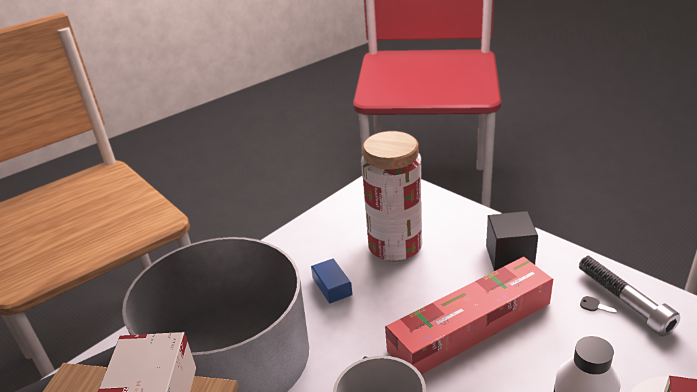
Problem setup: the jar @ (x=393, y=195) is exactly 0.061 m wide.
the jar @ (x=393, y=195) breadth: 0.061 m
